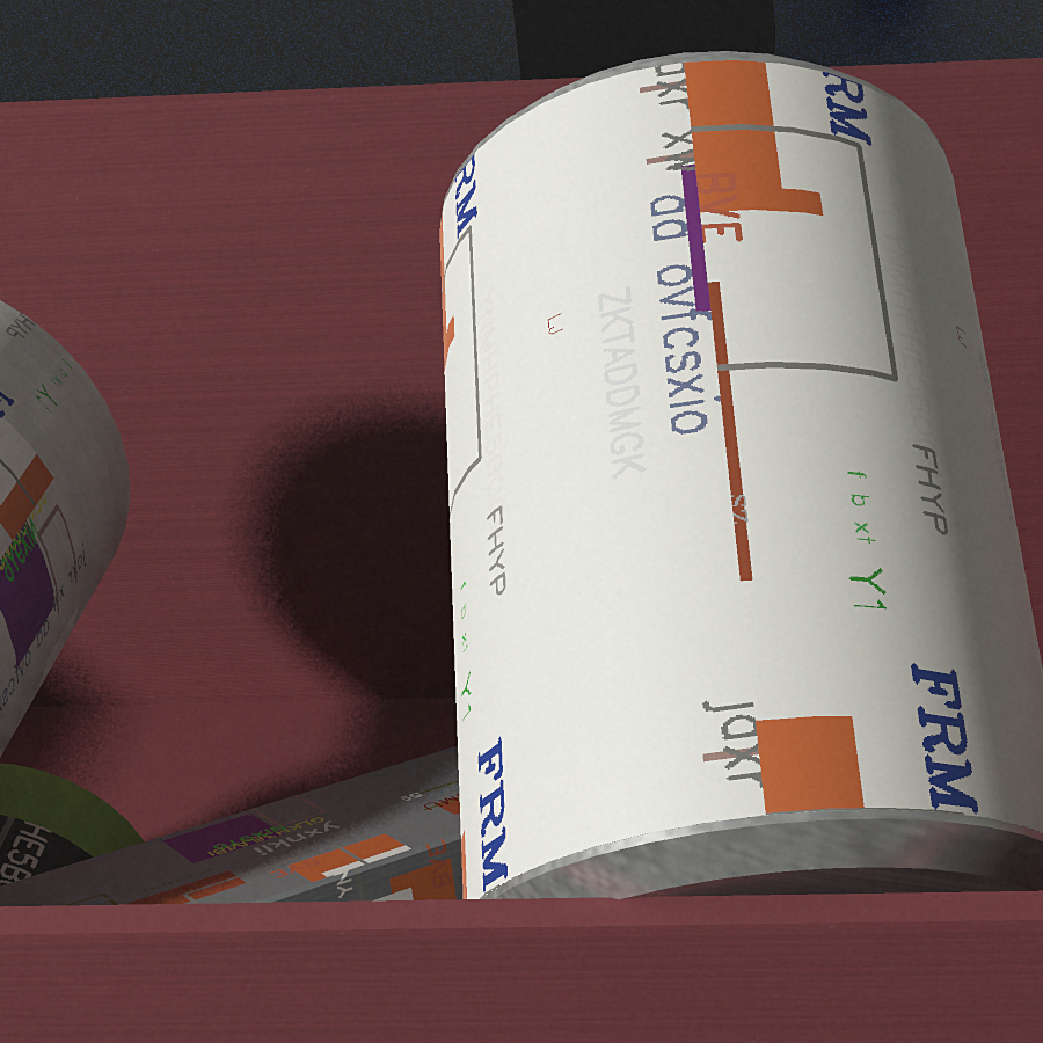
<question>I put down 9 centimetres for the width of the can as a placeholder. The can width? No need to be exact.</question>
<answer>Roughly 7 centimetres.</answer>
